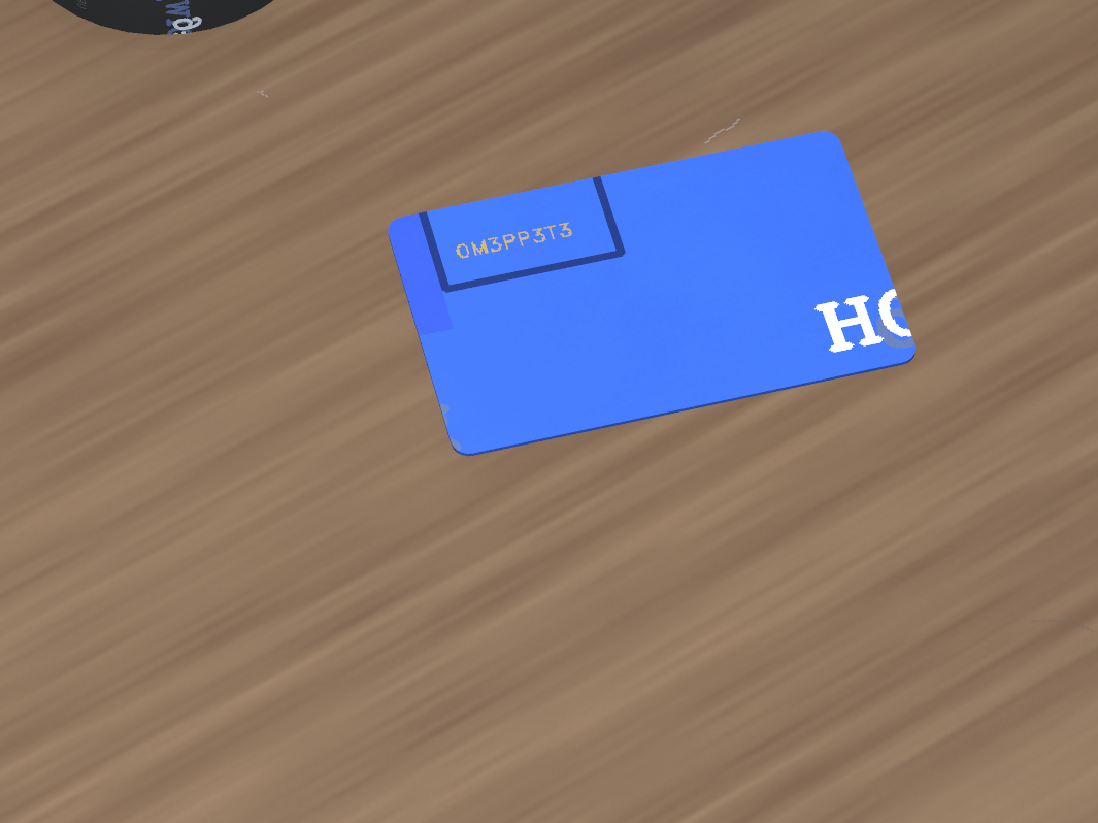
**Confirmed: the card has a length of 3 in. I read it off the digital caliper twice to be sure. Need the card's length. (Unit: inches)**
3 in.

